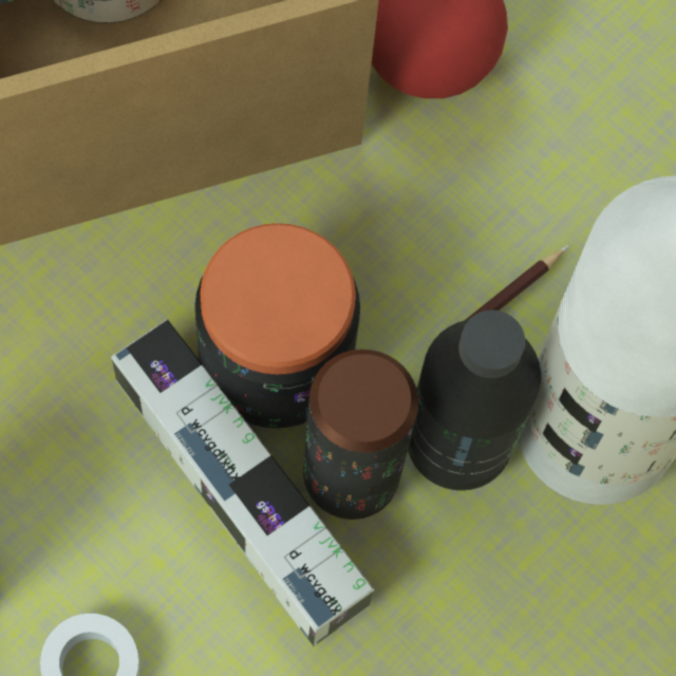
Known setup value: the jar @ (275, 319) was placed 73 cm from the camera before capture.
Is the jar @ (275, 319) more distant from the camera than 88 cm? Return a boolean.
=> False
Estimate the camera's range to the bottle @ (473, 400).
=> The camera is 69 cm from the bottle @ (473, 400).
